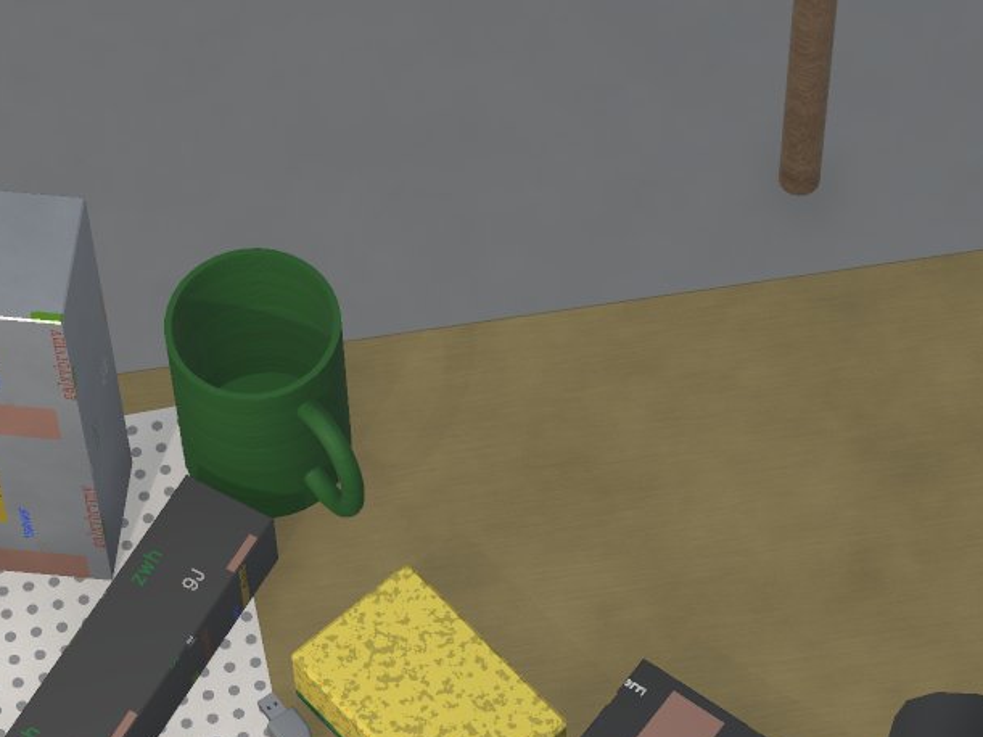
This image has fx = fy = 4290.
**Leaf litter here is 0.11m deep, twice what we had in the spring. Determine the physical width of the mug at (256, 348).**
It measures about 0.07m.

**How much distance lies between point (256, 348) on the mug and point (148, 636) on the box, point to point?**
I'd say 0.16m.

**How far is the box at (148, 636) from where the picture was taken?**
About 1.83m from the camera.

